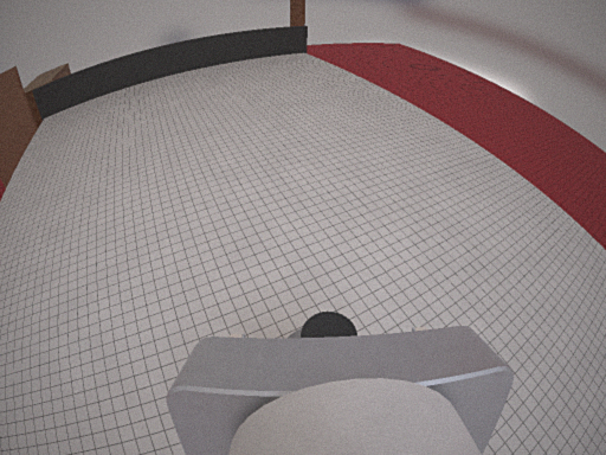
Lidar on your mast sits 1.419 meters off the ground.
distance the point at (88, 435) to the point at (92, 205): 0.388 meters
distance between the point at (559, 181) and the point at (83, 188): 2.821 meters
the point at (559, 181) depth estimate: 1.833 meters
